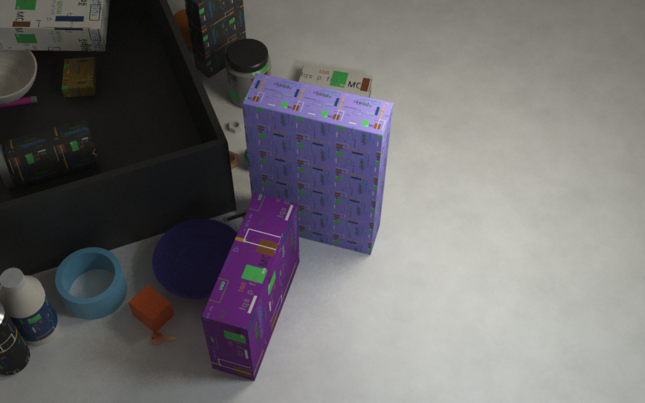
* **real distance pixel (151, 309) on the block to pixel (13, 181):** 327 mm
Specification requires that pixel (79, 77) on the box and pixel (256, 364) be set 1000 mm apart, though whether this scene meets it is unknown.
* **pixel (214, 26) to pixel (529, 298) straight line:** 676 mm
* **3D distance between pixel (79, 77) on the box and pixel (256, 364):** 628 mm
